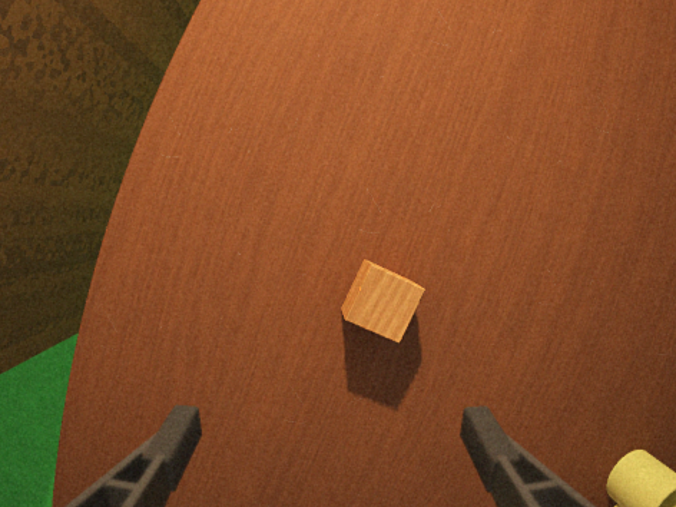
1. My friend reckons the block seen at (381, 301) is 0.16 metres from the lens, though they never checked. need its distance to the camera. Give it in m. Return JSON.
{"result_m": 0.322}
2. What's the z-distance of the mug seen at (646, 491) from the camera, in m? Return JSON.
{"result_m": 0.338}
